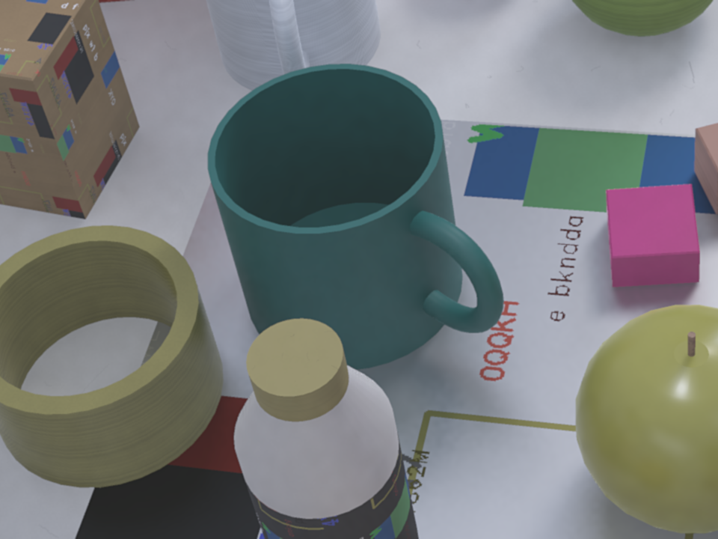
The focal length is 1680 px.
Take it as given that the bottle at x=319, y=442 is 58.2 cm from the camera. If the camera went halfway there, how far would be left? 29.1 cm
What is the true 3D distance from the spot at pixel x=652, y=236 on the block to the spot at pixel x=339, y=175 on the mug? Around 15 cm
